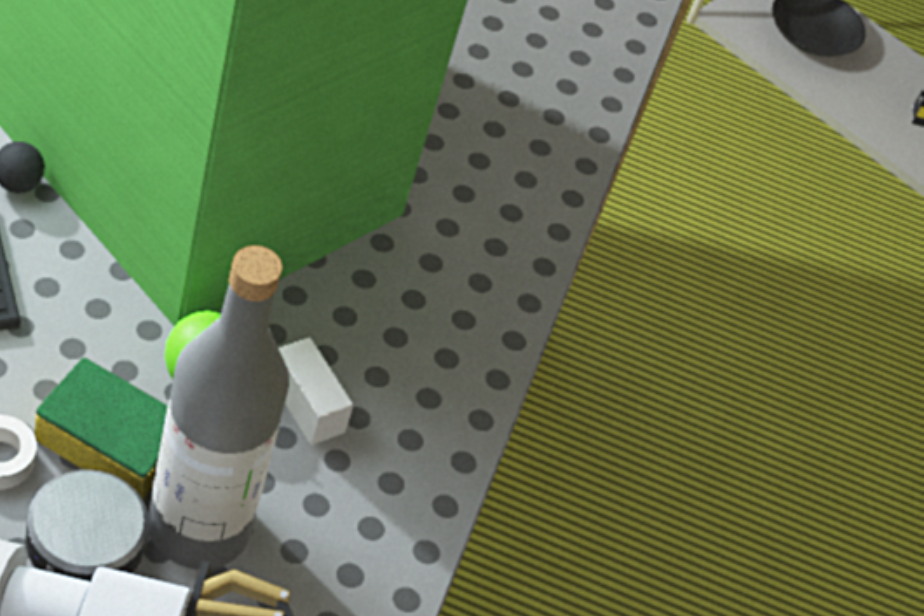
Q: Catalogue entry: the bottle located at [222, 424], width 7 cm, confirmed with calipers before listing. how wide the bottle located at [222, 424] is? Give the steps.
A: True span ≈ 7.0 cm (from the question)
No estimate is needed, so the answer is 7.0 cm.
